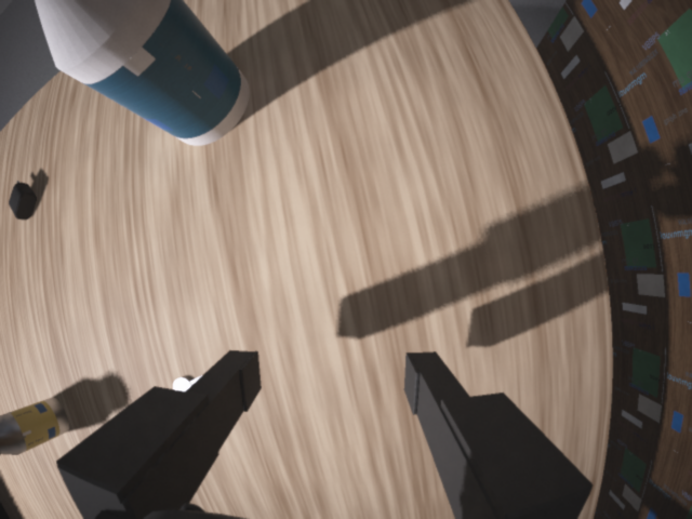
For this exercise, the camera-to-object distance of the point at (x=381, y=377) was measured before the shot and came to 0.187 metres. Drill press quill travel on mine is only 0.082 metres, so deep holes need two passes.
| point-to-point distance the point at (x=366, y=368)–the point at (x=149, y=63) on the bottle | 0.204 metres |
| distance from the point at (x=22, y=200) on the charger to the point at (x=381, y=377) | 0.392 metres |
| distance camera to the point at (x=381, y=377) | 0.187 metres |
